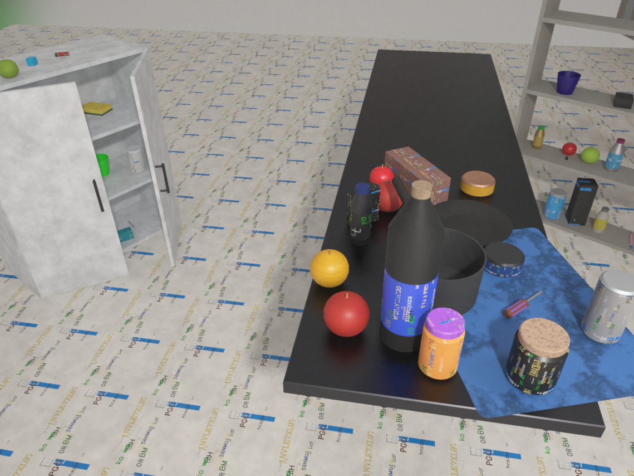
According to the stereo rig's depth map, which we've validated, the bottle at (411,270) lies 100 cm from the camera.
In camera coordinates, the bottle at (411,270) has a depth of 100 cm.
